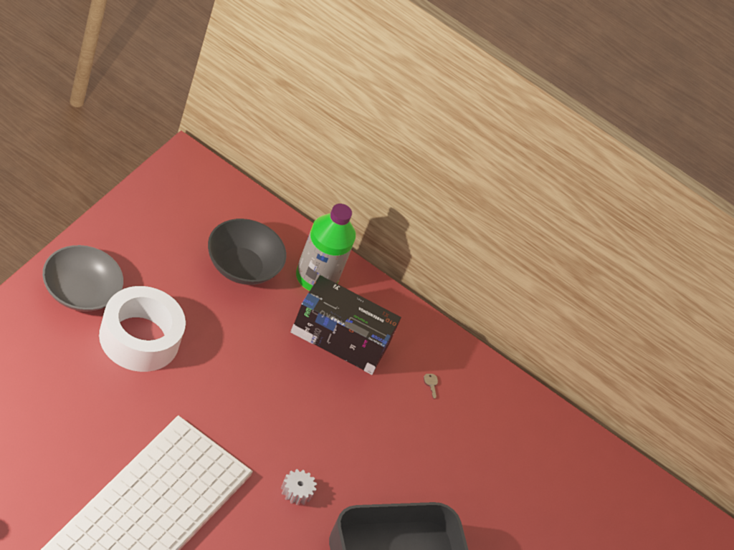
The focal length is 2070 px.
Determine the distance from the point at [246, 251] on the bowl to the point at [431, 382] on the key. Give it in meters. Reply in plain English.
It comes to 0.34 metres.
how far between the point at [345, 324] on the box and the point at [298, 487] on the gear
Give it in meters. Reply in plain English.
They're about 0.26 metres apart.
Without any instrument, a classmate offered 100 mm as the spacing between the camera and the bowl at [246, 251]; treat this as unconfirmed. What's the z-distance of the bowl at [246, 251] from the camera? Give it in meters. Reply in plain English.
Roughly 3.07 metres.
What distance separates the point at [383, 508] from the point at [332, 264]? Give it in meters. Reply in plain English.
Just about 0.4 metres.
